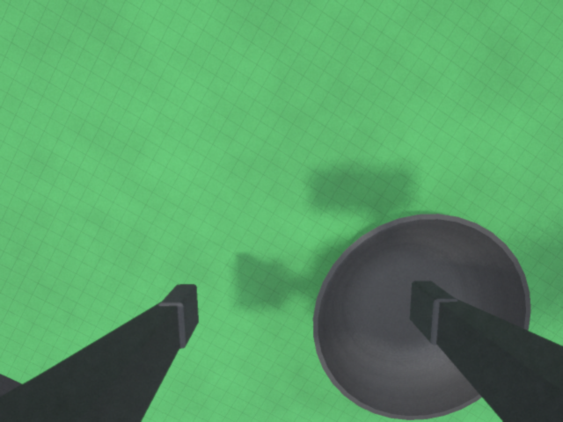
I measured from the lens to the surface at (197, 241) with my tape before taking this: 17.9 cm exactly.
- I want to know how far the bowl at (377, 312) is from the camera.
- 18.5 cm
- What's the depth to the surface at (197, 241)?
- 17.9 cm
